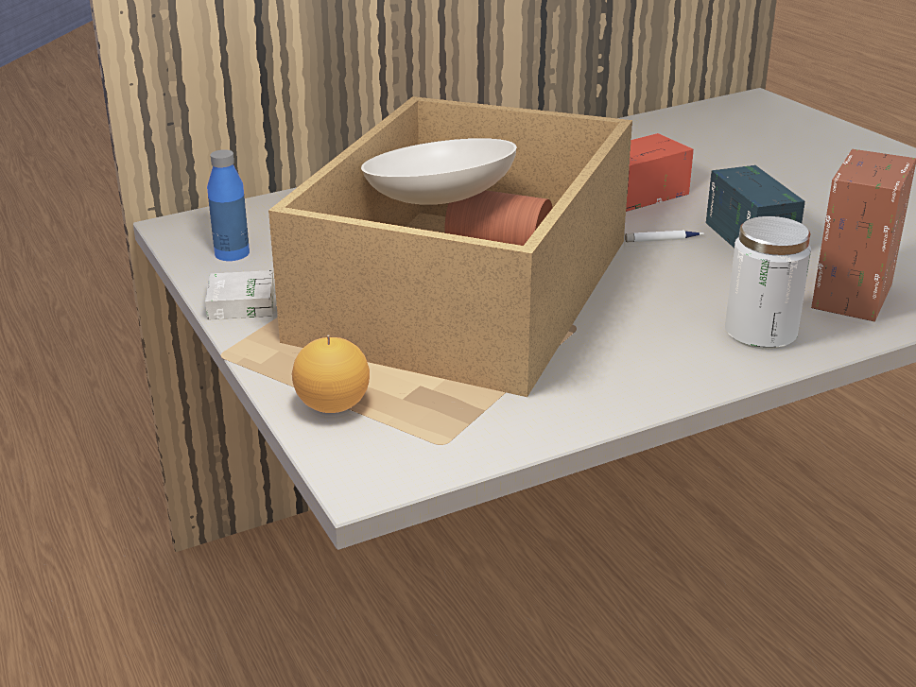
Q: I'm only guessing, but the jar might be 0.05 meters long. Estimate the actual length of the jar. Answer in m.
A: about 0.15 meters
